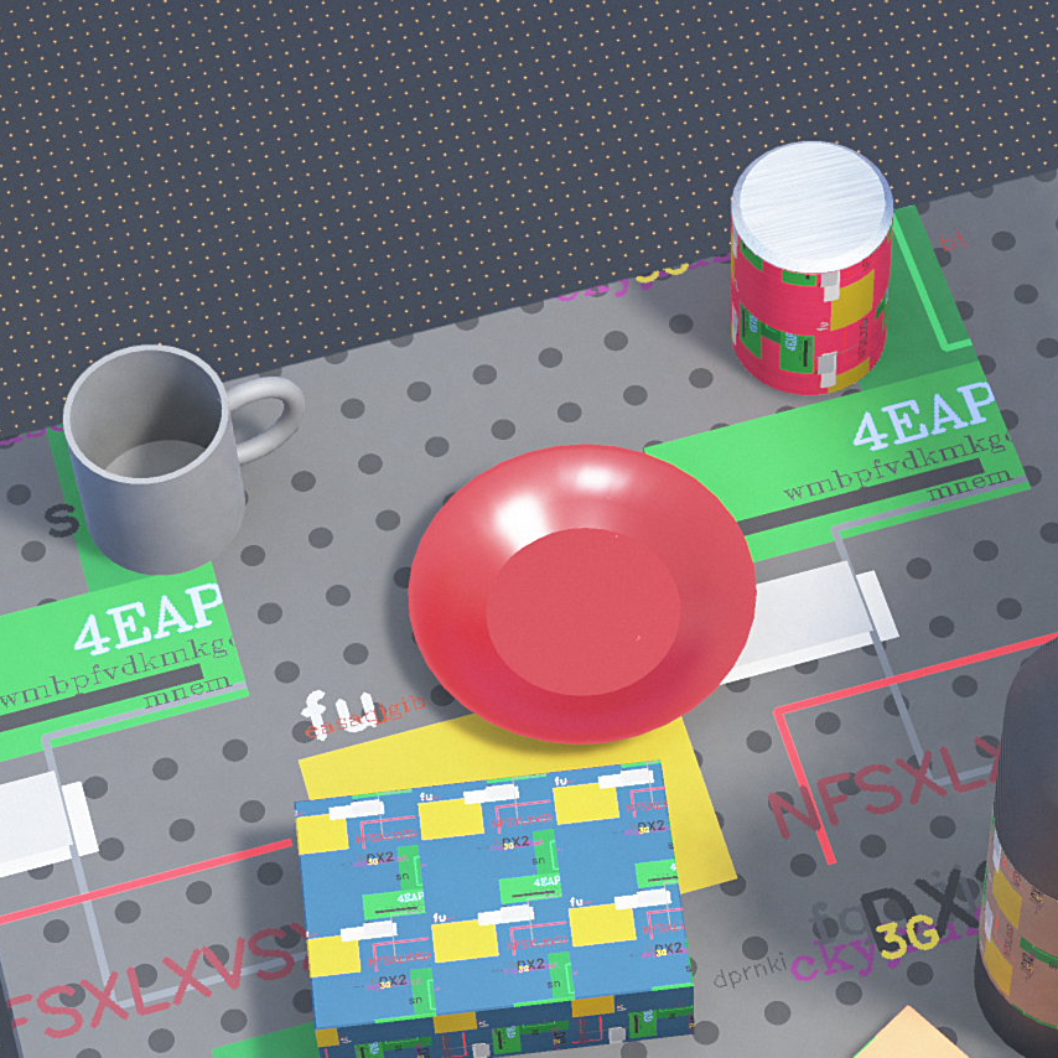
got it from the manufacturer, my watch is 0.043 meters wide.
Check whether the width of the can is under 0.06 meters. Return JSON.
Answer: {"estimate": false}
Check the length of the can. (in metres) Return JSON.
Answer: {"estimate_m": 0.13}
